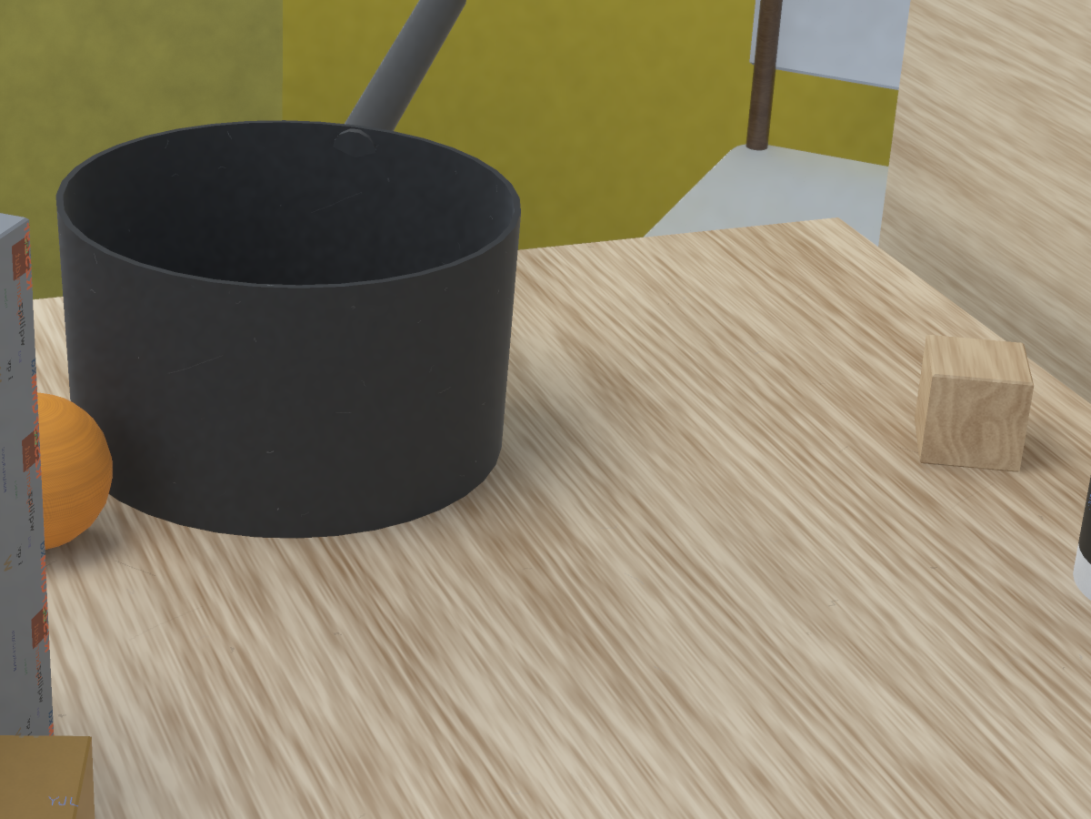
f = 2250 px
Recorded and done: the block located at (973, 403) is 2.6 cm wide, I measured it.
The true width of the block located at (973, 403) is 2.6 cm.
